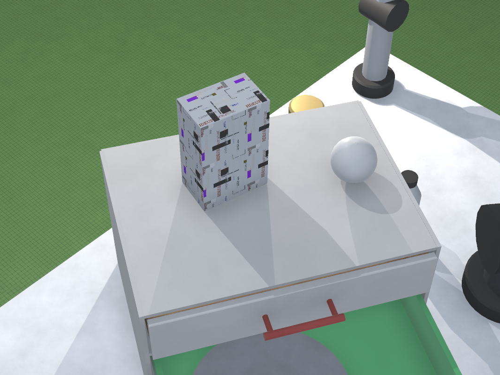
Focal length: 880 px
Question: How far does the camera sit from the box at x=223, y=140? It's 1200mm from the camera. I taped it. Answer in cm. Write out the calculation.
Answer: Depth ≈ 120.0 cm (as stated)
No estimate is needed, so the answer is 120.0 cm.
